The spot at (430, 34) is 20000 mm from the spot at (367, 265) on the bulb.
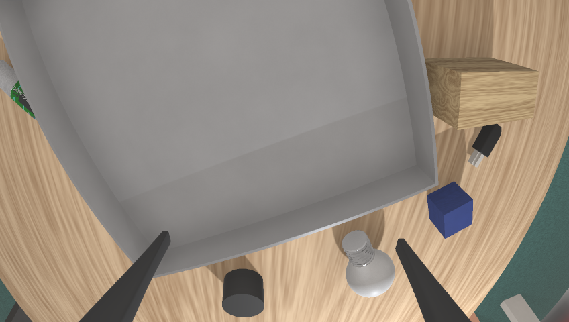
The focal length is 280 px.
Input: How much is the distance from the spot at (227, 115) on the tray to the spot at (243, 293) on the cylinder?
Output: approx. 171 mm
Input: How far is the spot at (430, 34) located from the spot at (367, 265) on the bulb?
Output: Roughly 212 mm. The 20000 mm figure must have the wrong number or unit.
